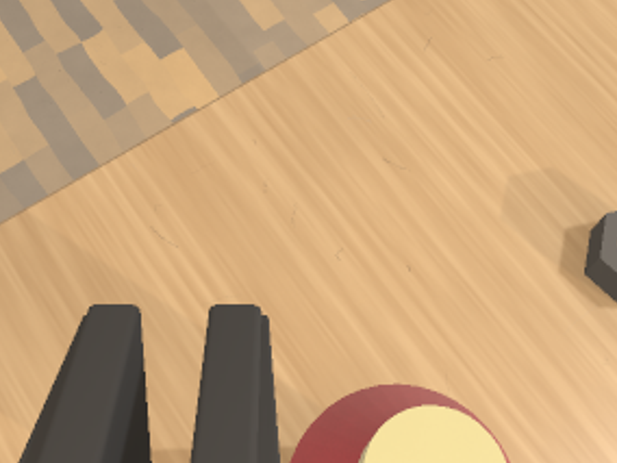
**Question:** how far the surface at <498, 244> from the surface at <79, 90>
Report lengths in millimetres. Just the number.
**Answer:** 1018

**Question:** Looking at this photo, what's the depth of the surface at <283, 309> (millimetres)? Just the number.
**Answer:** 334

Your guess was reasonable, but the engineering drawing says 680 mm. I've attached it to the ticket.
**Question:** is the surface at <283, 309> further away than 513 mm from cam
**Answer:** yes

